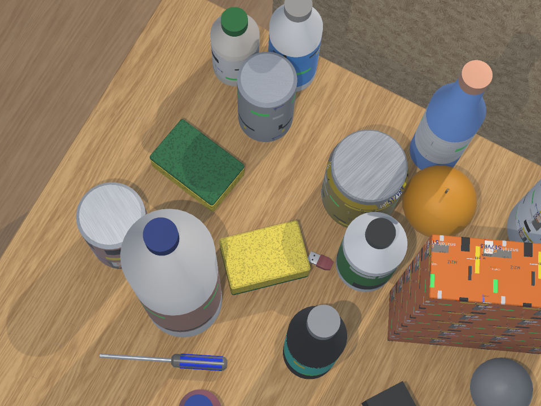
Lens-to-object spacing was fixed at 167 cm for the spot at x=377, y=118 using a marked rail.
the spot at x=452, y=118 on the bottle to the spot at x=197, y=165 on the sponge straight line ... 42 cm
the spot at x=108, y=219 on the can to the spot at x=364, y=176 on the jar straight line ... 38 cm
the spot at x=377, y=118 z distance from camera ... 167 cm
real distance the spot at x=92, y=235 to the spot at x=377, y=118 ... 53 cm
